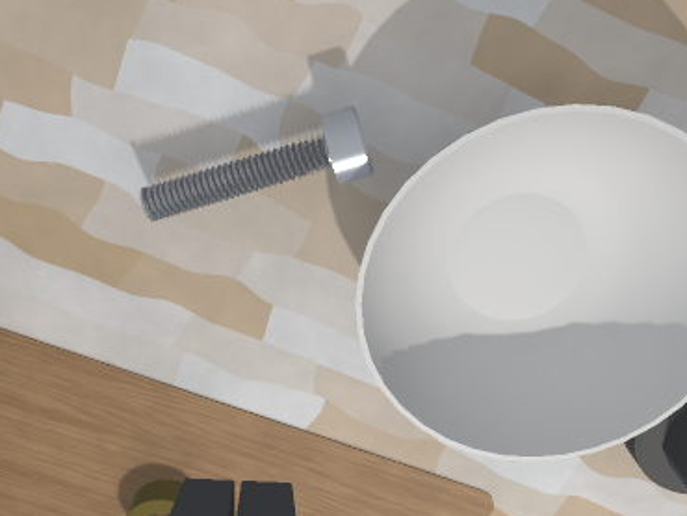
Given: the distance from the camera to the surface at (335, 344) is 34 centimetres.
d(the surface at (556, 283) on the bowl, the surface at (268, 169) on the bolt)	15.2 centimetres
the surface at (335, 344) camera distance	34 centimetres
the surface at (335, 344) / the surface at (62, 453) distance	16.7 centimetres
